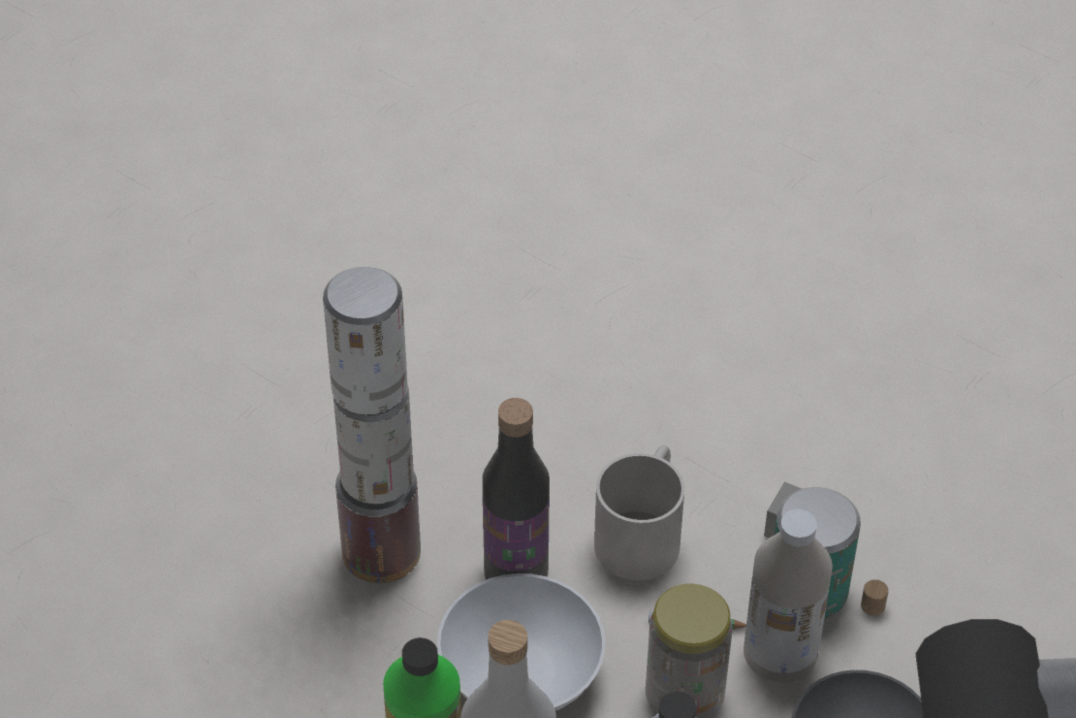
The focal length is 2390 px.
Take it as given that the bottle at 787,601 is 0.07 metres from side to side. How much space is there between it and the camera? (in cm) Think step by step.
Actual size ≈ 7.0 cm (as stated)
Opposite edges: (751, 590), (826, 600)
Size in the image = √((826 - 751)² + (600 - 590)²) = 76 px
Distance from the camera = focal length × actual size / size in the image = 2390 × 7.0 / 76 = 220.1 cm
